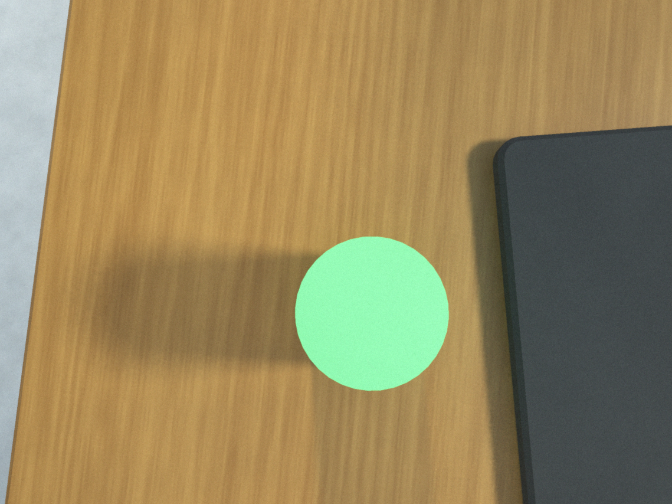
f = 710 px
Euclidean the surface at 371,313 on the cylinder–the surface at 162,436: 4.5in
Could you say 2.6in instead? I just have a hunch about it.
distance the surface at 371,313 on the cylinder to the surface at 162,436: 4.5in
